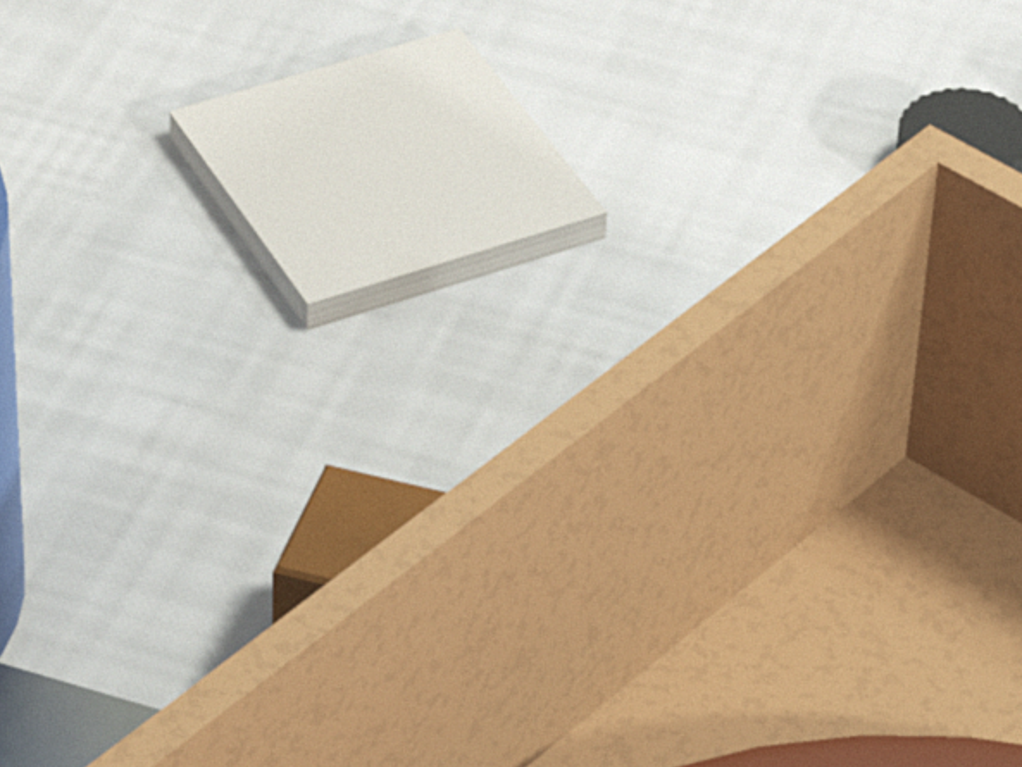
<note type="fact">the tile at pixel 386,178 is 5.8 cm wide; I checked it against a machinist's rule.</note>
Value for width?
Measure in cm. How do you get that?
True size = 5.8 cm, as given
Answer: 5.8 cm
